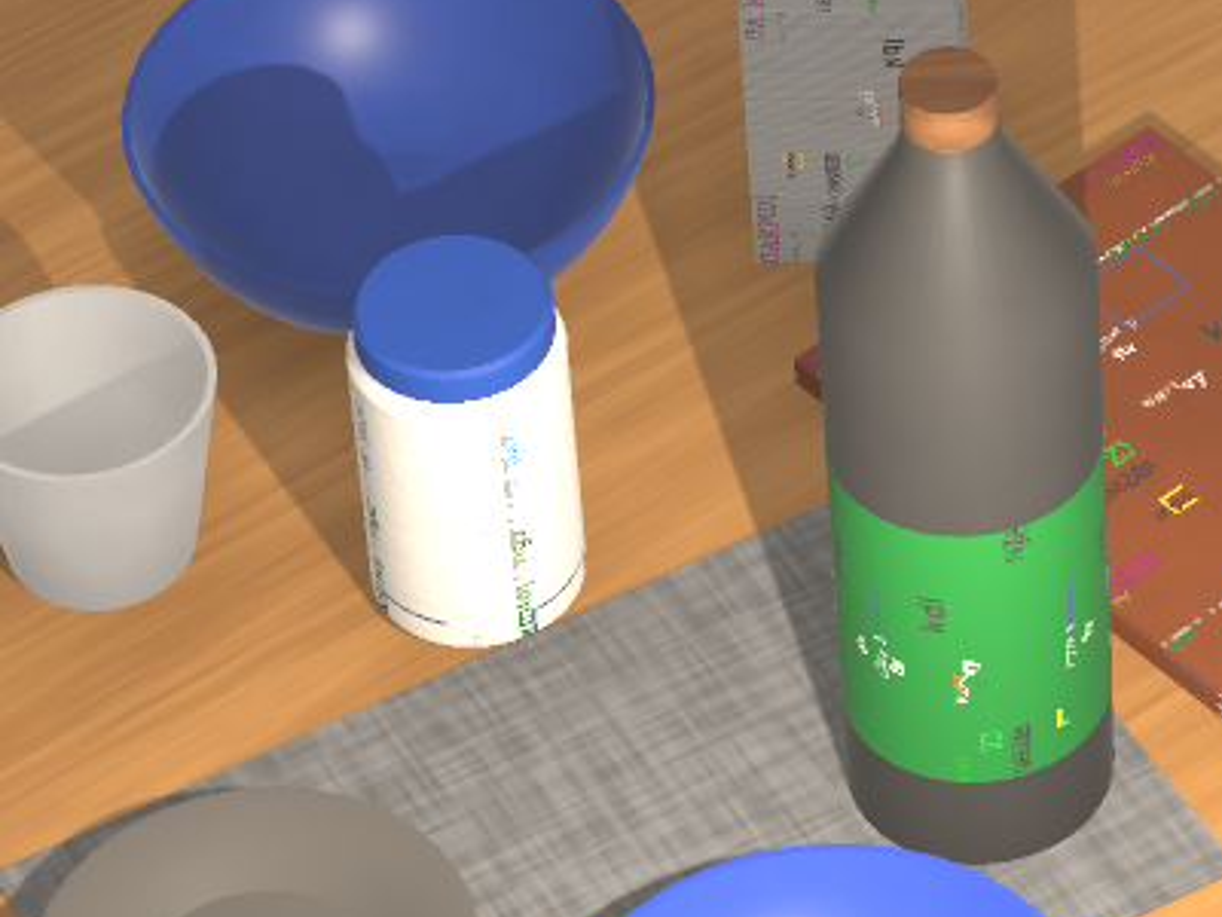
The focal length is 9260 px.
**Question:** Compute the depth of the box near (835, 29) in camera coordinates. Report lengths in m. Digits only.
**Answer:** 3.12

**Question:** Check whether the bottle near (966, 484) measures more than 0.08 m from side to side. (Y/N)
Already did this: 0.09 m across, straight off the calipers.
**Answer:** Y

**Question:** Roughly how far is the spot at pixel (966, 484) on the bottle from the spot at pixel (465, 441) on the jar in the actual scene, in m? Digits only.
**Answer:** 0.21

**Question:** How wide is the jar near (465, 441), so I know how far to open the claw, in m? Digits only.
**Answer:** 0.07

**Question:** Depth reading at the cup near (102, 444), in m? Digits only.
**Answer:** 3.23

